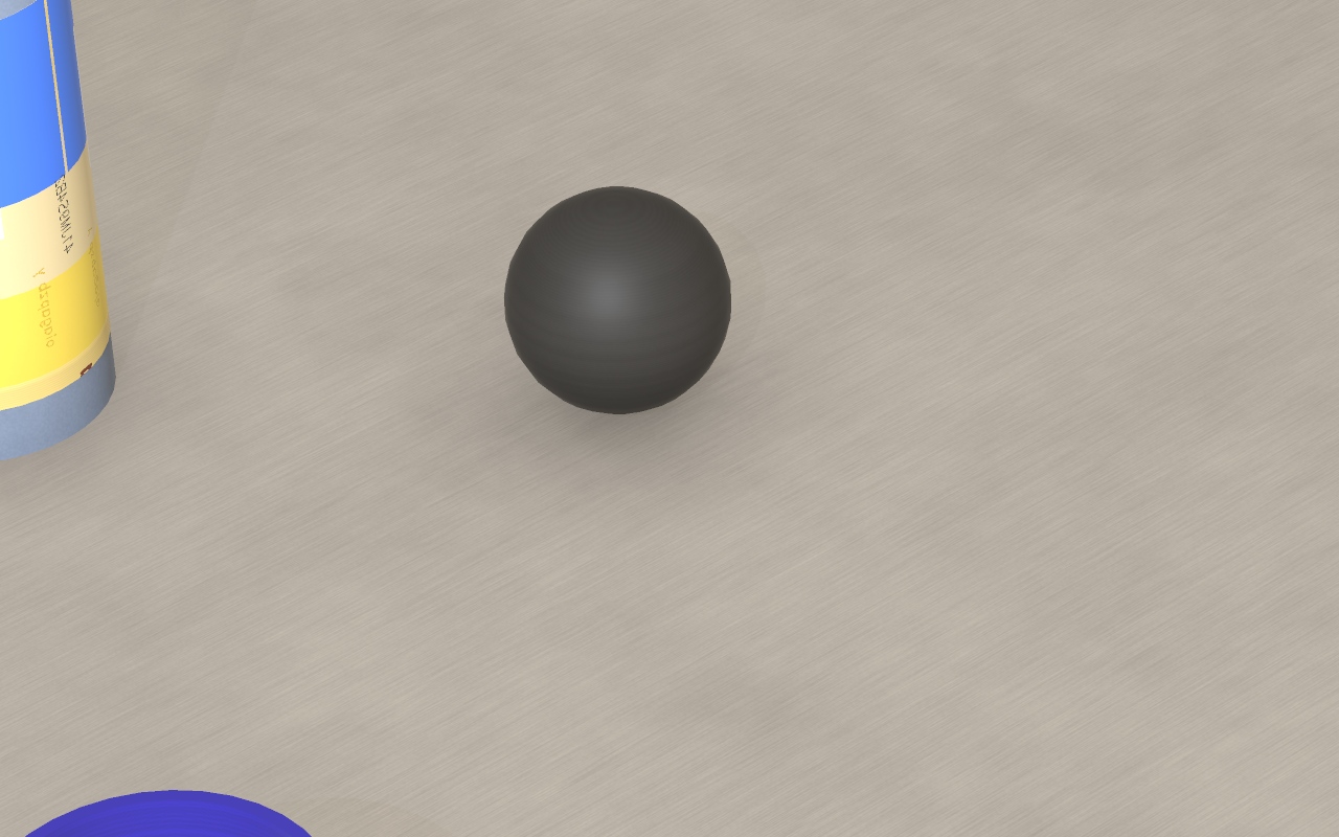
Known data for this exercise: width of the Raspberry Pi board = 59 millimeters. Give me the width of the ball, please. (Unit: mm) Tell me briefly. The physical width of the ball comes out to 56 millimeters.
